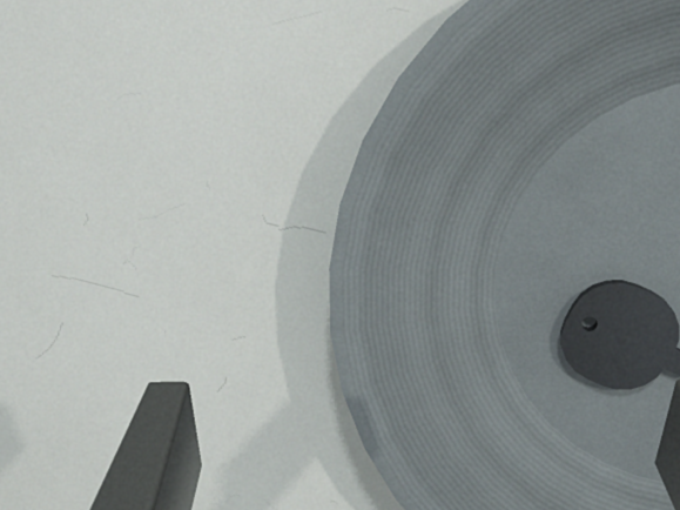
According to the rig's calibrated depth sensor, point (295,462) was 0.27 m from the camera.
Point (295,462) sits 0.27 m from the camera.
